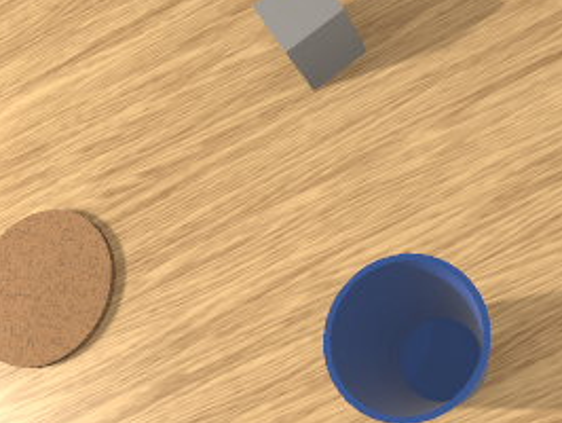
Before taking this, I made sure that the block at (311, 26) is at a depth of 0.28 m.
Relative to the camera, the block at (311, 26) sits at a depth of 0.28 m.
